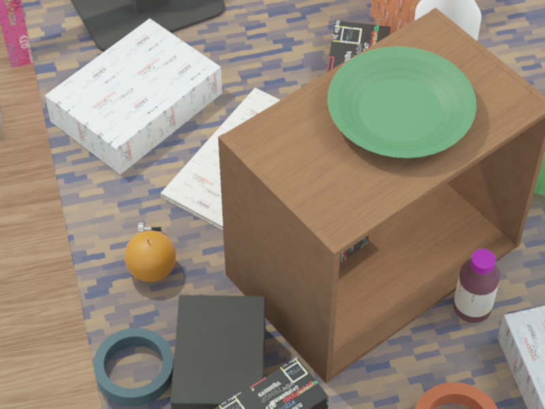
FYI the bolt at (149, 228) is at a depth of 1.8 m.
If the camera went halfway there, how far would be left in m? 0.9 m
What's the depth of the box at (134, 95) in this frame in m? 1.89 m
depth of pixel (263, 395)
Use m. 1.44 m
